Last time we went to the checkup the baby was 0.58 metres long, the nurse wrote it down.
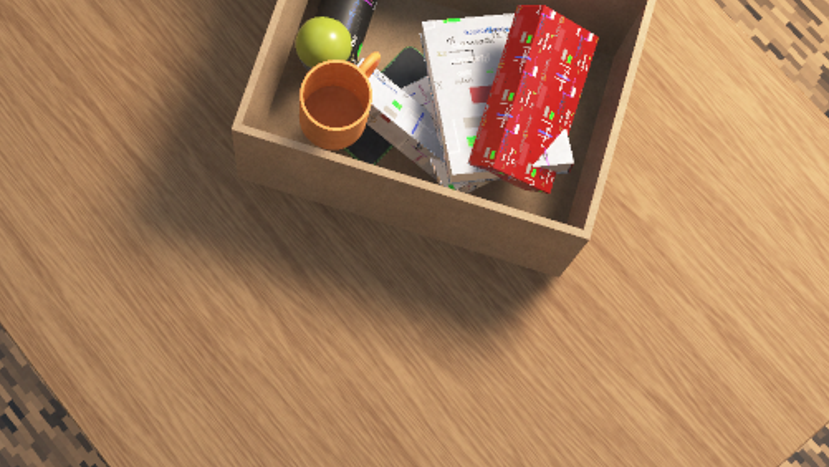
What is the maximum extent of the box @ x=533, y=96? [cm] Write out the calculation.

Depth ≈ 144.5 cm
Edges: (507, 181), (560, 15)
Apparent span = √((560 - 507)² + (181 - 15)²) = 174 px
Focal length ≈ 1320 px
Real span = depth × apparent span / focal length = 144.5 × 174 / 1320 = 19.0 cm
